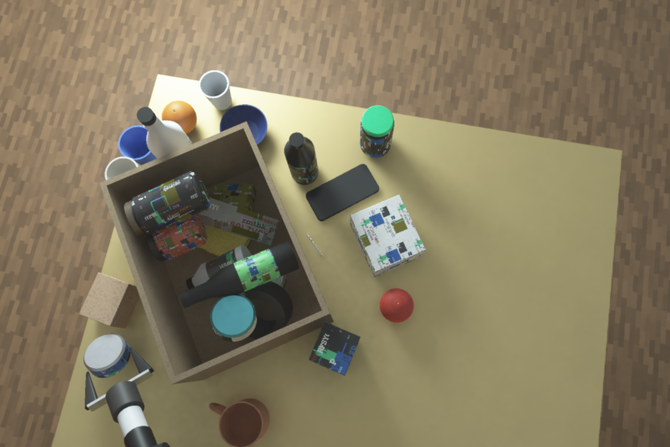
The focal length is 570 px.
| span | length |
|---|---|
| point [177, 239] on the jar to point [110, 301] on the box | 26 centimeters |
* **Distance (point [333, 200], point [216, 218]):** 33.5 centimeters
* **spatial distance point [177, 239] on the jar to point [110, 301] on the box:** 26 centimeters
